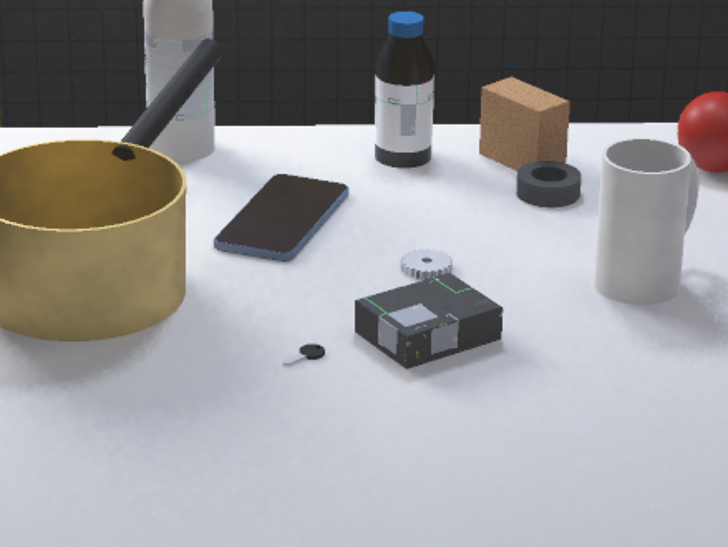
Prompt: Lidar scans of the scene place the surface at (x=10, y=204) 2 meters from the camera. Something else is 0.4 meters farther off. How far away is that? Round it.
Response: That would be 2.4 meters.

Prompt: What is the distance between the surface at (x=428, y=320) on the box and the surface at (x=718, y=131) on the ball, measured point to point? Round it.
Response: 0.4 meters

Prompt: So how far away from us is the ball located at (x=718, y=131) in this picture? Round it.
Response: It's 2.2 meters away.

